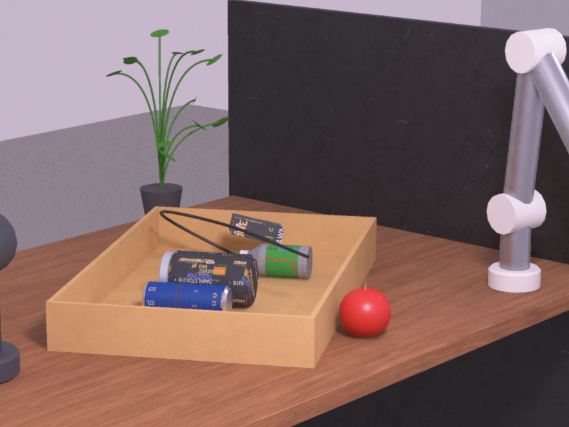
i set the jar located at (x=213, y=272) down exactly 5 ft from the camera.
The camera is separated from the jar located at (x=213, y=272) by 5 ft.
